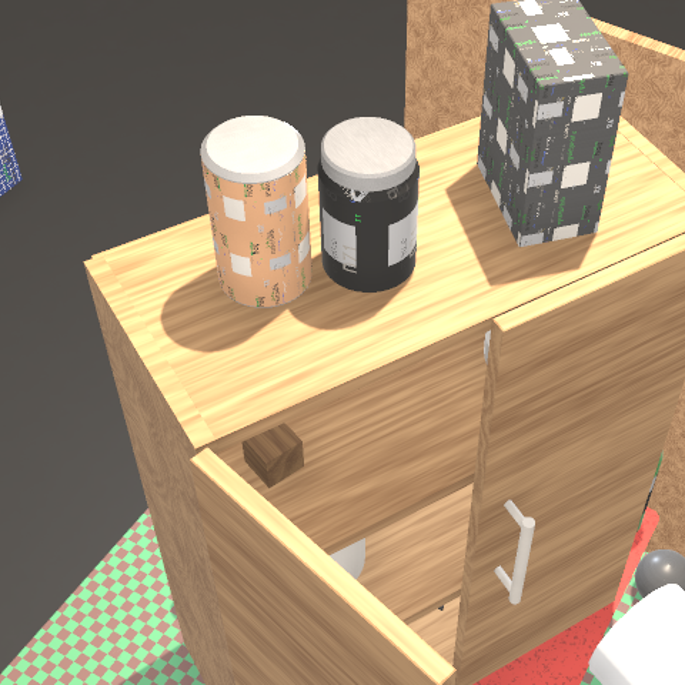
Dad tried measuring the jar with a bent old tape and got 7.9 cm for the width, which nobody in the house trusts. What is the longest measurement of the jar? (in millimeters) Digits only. 121
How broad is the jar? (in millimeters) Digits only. 65
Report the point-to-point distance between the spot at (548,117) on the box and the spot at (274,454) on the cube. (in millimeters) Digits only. 347
